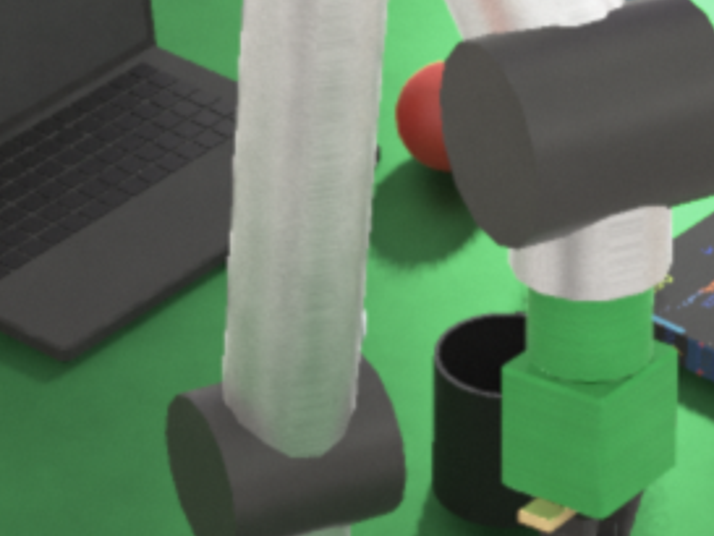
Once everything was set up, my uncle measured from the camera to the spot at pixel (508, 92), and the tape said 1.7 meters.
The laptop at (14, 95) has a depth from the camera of 2.74 meters.
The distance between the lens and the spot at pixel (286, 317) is 2.07 meters.
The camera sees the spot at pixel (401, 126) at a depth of 2.7 meters.
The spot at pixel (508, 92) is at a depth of 1.7 meters.
